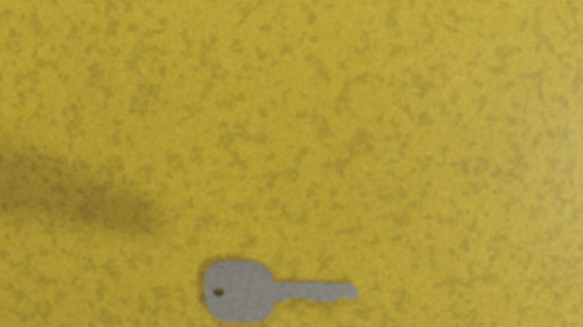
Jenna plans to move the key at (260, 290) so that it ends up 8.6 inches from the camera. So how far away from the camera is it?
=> 7.9 inches.
